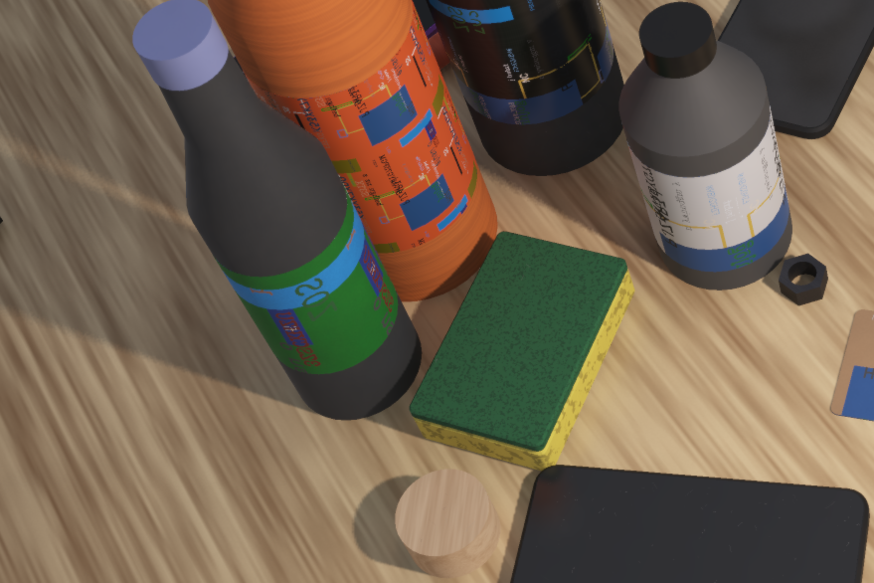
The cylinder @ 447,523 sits 0.78 m from the camera.
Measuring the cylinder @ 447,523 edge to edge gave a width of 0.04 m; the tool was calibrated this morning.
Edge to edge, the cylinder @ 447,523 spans 0.04 m.
